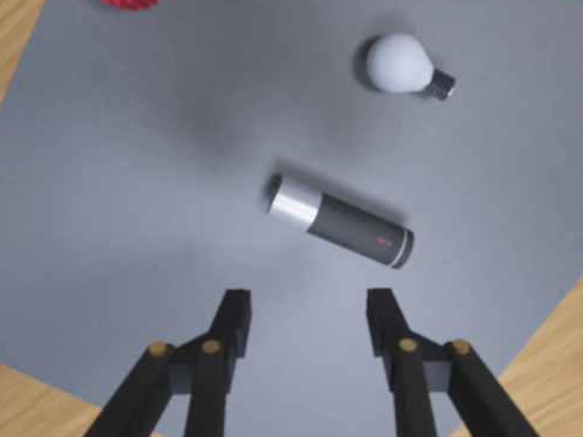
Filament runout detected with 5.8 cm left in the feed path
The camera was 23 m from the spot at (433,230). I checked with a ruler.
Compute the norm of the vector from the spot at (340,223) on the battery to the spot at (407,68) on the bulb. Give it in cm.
approx. 7.4 cm
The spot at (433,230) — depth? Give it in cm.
I think there's been a mix-up: it looks like 23 cm, not 23 m.
